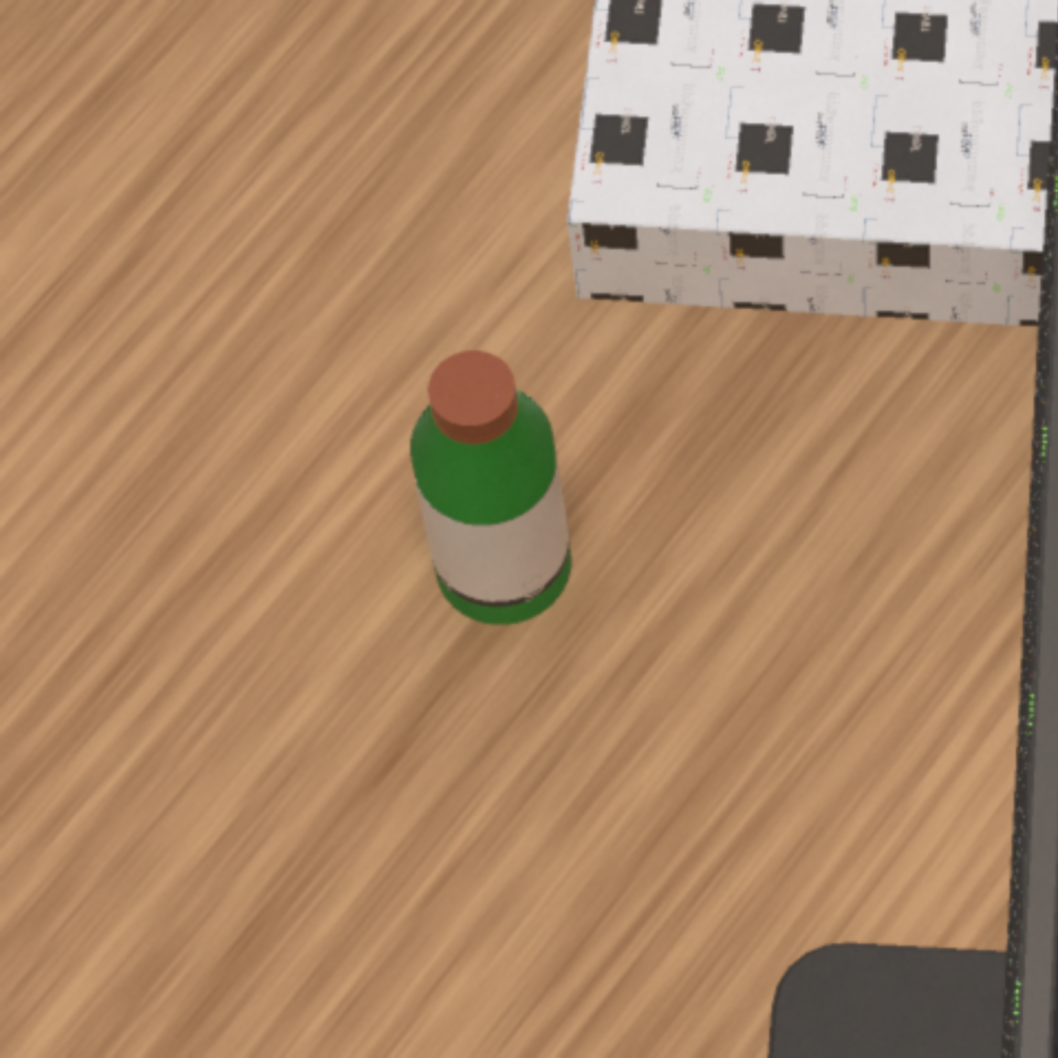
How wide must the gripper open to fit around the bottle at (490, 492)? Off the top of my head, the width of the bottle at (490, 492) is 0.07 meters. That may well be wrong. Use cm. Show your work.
Depth ≈ 142.7 cm
Opposite edges: (419, 499), (559, 476)
Span in pixels = √((559 - 419)² + (499 - 476)²) = 142 px
Focal length ≈ 4040 px
Real span = depth × span in pixels / focal length = 142.7 × 142 / 4040 = 5.0 cm
